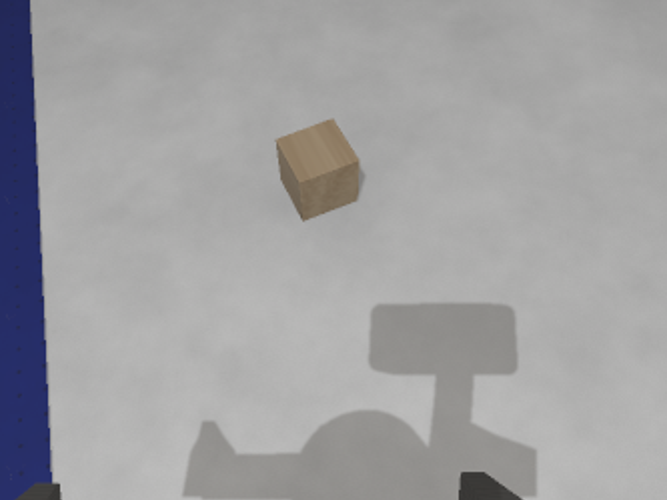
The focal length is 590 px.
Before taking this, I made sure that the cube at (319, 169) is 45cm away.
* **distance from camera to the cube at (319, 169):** 45cm
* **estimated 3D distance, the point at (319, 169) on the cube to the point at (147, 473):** 25cm
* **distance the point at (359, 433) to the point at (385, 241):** 15.5cm
